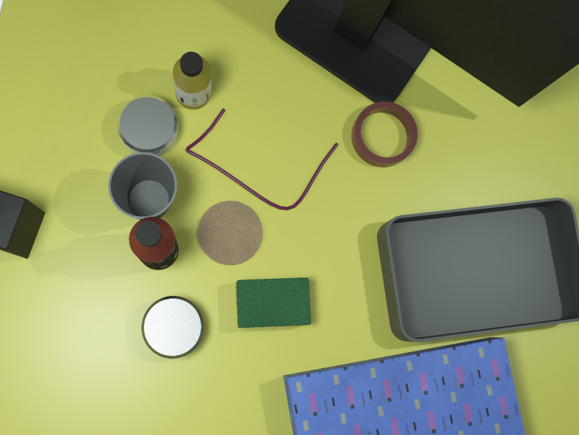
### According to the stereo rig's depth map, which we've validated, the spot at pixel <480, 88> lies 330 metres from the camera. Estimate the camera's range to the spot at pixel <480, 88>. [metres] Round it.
330 metres can't be right. It looks like about 1.06 metres.

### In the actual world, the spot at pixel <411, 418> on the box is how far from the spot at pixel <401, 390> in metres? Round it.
0.04 metres

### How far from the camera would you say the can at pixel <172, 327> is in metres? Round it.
0.91 metres

